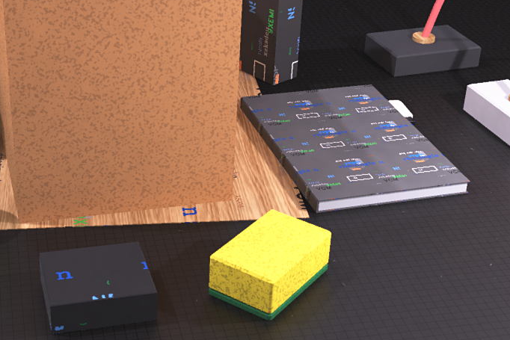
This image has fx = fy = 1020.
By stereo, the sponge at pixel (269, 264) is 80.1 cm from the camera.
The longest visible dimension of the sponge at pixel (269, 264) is 9.9 cm.
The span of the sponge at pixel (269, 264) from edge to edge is 6.9 cm.
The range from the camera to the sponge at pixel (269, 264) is 80.1 cm.
